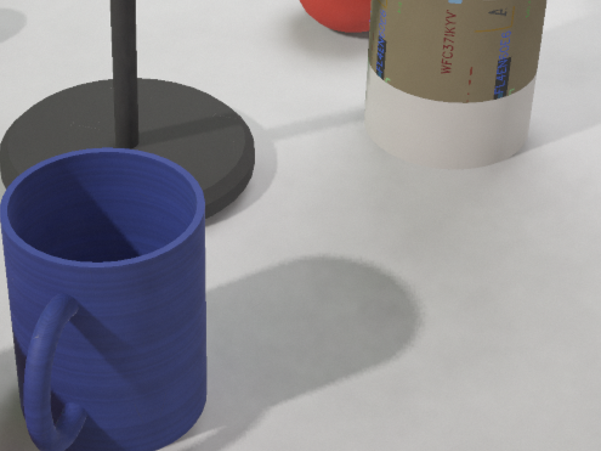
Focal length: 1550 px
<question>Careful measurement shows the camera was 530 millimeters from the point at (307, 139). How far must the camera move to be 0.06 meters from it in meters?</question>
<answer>0.47 meters</answer>
